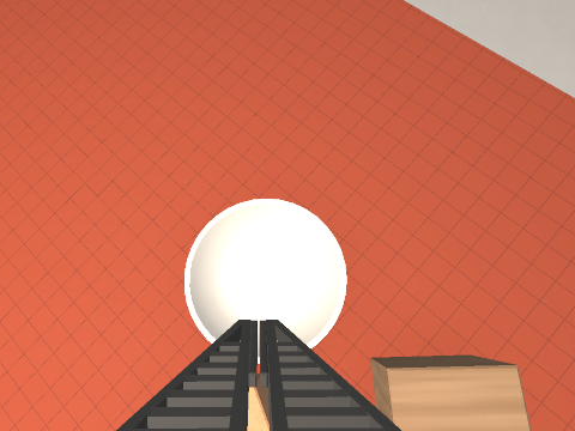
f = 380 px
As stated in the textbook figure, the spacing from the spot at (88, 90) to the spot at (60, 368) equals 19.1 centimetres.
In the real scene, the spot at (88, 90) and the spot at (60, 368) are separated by 19.1 centimetres, point to point.
